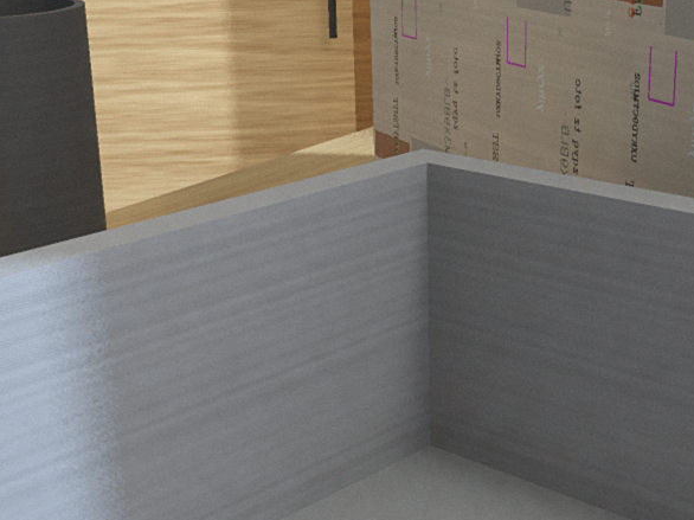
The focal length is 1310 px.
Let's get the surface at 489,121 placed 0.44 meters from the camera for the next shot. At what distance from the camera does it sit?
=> Roughly 0.414 meters
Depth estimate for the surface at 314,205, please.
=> Roughly 0.28 meters
